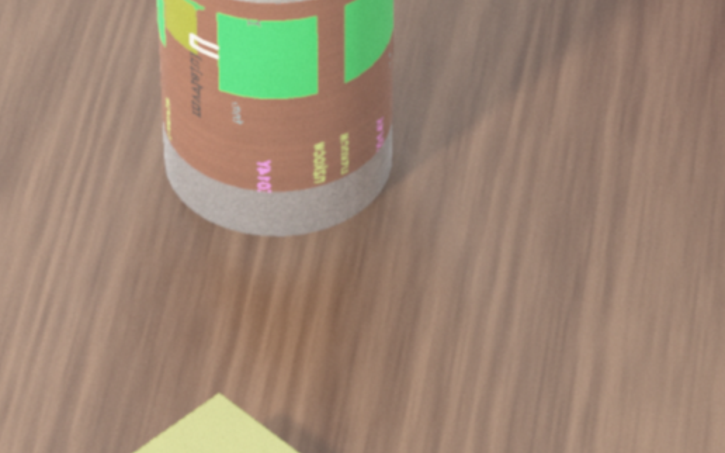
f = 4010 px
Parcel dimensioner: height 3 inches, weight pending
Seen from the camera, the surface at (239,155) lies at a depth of 38.1 inches.
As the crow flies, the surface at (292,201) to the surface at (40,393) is 3.2 inches.
